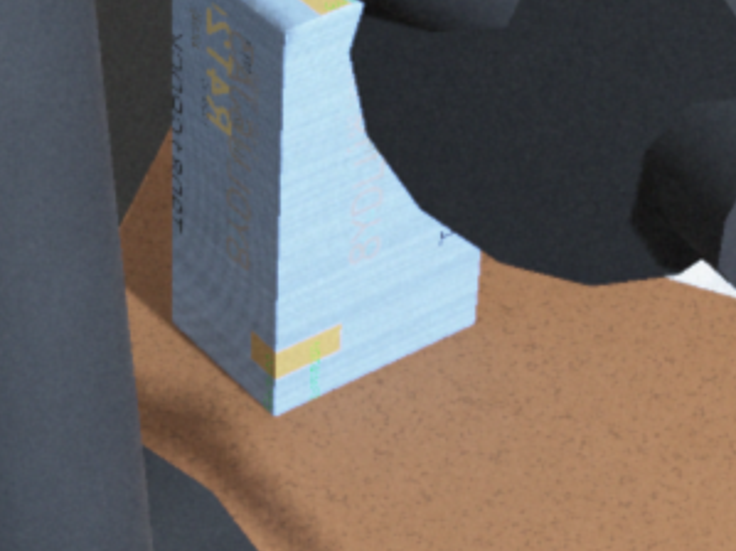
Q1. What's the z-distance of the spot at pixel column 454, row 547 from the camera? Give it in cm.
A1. 104.3

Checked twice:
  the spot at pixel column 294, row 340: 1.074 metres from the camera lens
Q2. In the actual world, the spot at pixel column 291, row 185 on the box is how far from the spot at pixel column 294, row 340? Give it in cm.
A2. 7.1

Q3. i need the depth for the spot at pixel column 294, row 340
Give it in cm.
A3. 107.4

